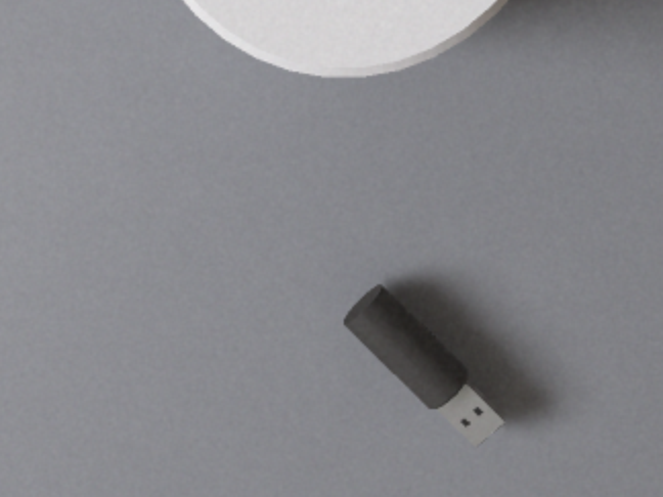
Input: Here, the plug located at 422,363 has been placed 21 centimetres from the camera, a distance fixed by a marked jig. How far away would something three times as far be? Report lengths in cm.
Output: 63 centimetres
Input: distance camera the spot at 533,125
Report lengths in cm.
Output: 21 centimetres
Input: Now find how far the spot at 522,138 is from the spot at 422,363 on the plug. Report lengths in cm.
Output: 5 centimetres
